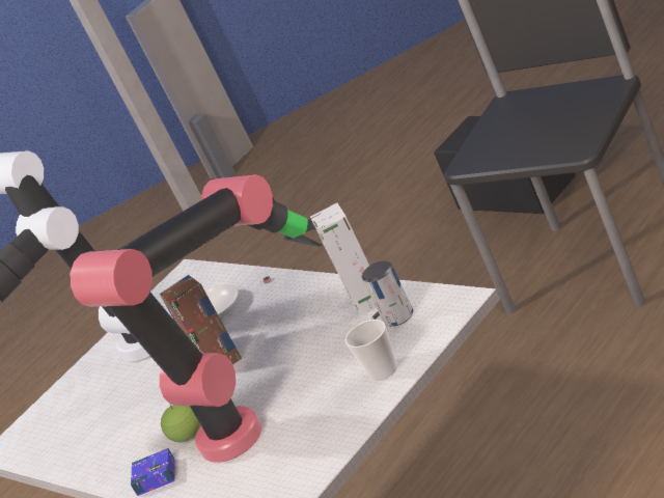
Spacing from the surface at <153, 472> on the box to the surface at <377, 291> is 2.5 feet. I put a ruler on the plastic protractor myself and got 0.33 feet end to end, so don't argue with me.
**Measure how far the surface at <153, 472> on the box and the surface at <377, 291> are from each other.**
2.5 feet

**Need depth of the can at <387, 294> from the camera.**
13.9 feet

